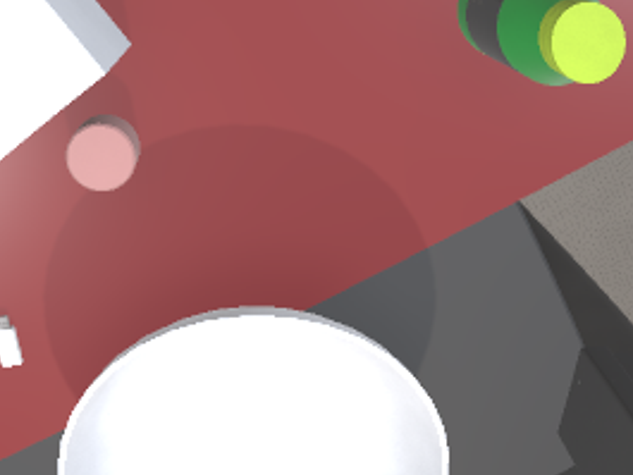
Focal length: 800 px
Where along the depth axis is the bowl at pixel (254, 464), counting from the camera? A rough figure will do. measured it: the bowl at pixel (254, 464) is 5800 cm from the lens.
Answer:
About 44 cm, going by the photo. Is 5800 cm a typo?
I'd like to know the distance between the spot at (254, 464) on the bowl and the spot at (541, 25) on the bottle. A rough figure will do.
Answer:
Somewhere around 29 cm.
